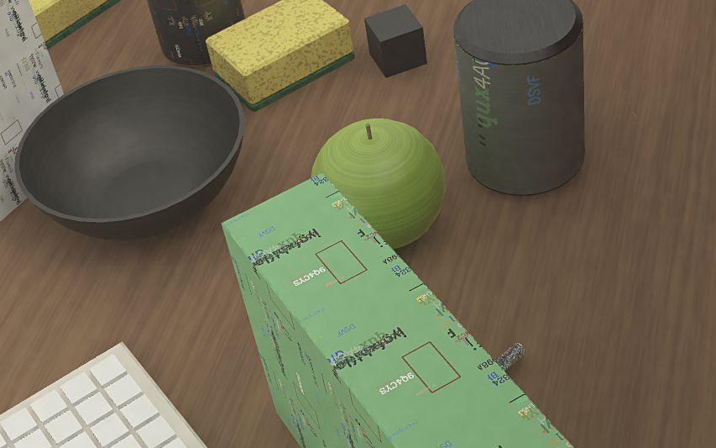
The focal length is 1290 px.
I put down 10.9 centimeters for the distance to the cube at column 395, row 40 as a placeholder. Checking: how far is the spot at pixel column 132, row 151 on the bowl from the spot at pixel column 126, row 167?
1.4 centimeters.
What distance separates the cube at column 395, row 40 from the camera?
88.3 centimeters.
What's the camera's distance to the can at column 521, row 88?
73.6 centimeters.
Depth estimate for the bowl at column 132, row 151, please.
87.1 centimeters.
